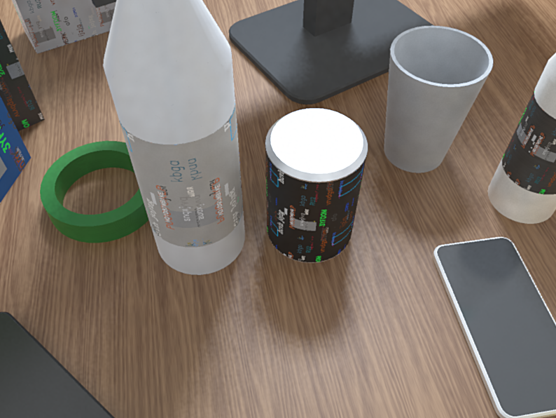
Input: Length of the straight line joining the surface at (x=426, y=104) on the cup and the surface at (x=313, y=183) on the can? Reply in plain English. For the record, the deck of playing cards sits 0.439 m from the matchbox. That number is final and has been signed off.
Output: 0.138 m
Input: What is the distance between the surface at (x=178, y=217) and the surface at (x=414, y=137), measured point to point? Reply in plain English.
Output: ~0.224 m
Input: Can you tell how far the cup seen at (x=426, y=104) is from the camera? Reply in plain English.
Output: About 0.44 m.
